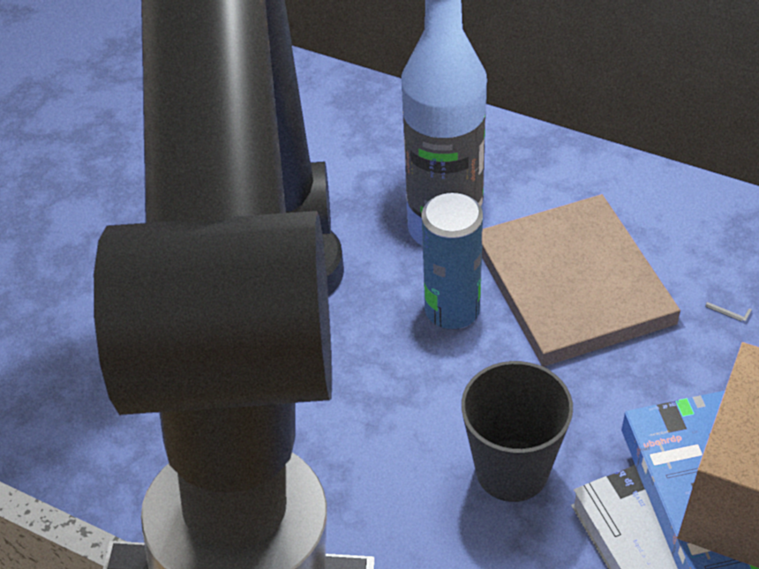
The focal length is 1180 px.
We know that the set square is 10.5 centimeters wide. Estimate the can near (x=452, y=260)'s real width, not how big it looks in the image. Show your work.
Depth ~ 104.8 cm
Edges: (423, 261), (481, 261)
Size in pixels = 481 - 423 = 58 px
Actual size = depth * size in pixels / focal length = 104.8 * 58 / 1180 = 5.2 cm
